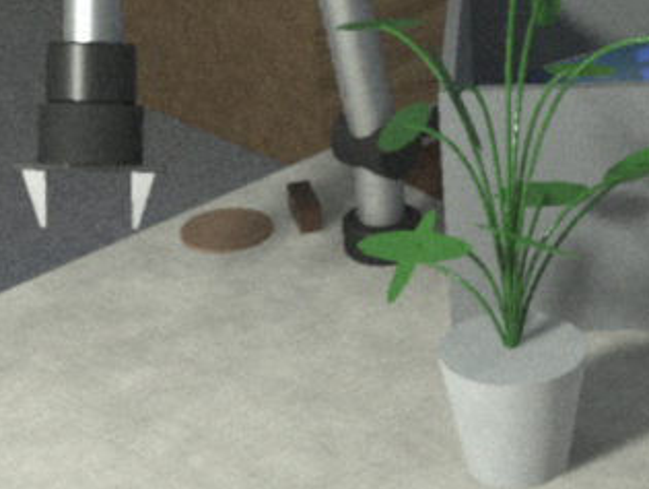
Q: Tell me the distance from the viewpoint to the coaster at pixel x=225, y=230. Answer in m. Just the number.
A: 1.92
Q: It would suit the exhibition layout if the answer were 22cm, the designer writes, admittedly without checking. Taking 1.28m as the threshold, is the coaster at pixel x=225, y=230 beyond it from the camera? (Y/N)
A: Y
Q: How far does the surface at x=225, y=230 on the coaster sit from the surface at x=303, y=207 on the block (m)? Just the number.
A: 0.08
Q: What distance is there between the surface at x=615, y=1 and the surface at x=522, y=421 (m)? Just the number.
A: 0.63
